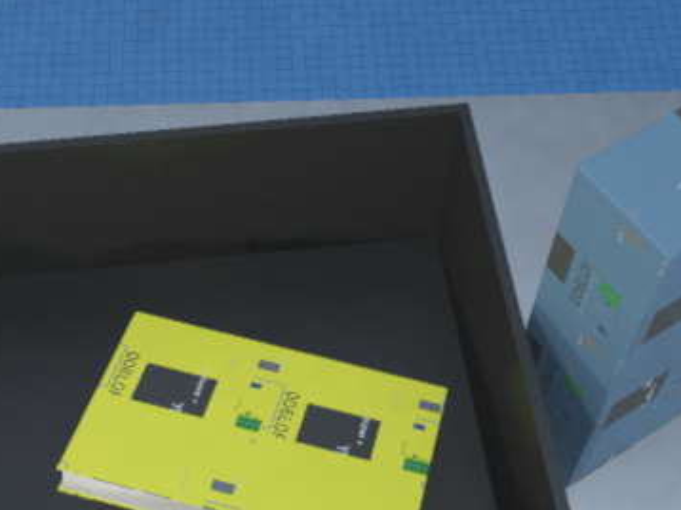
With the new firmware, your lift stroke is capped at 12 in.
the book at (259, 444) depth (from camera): 26 in
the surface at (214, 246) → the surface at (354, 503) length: 9 in
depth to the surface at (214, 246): 32 in
